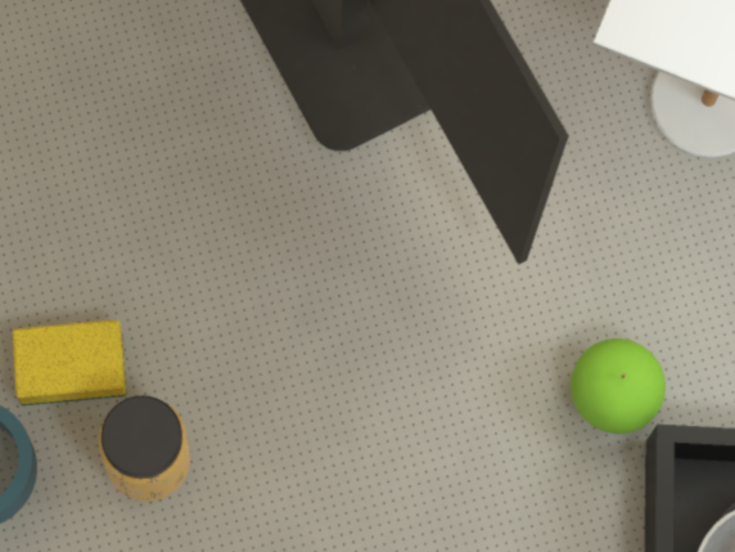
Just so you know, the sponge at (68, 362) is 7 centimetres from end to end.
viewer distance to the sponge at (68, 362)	173 centimetres
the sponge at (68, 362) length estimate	7 centimetres
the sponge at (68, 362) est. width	5 centimetres
